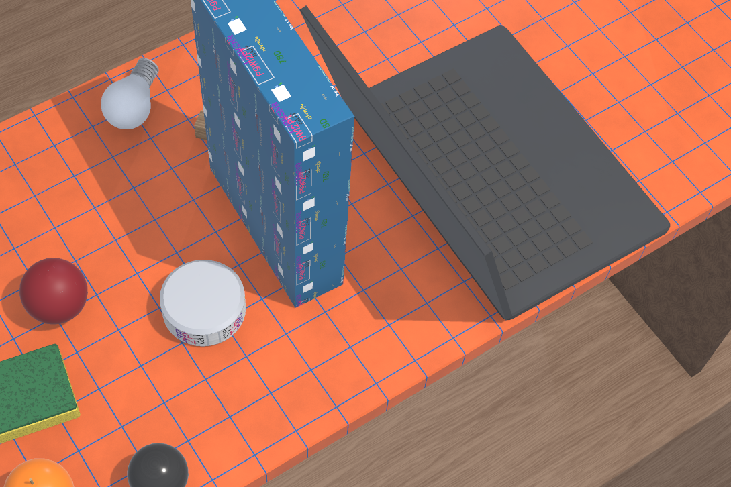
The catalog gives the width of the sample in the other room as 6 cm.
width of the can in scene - 8 cm
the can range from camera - 122 cm
